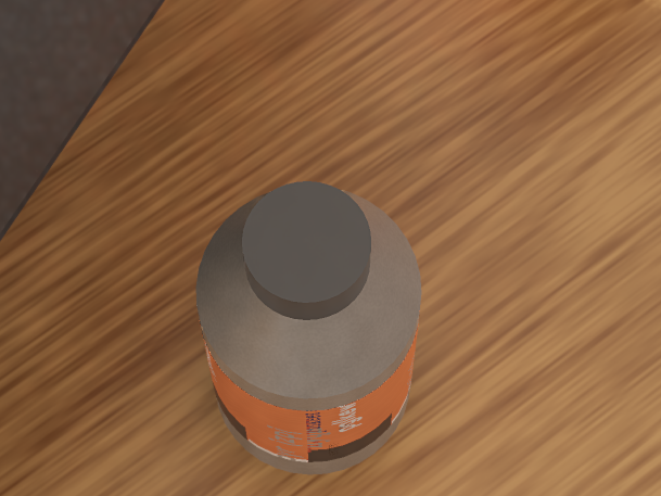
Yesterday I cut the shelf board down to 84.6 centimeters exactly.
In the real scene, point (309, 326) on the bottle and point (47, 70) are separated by 10.2 centimeters, point to point.
